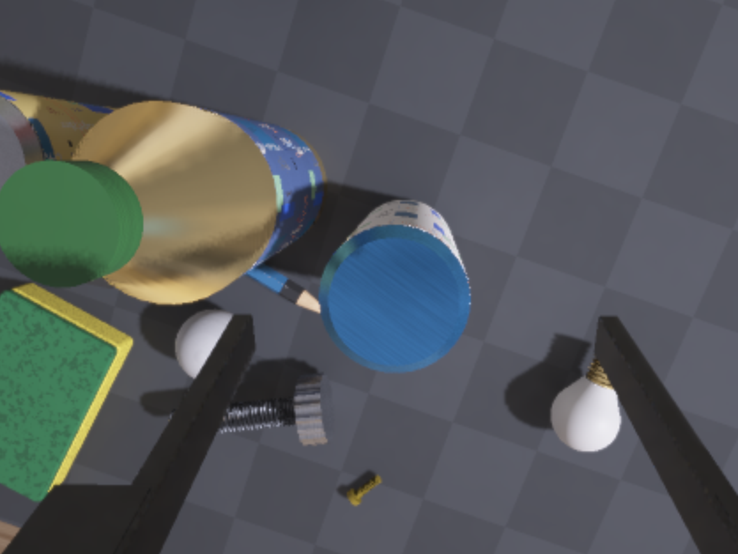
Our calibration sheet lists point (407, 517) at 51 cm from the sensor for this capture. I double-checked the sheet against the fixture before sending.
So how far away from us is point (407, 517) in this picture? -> 51 cm
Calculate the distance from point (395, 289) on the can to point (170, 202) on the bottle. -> 10.7 cm
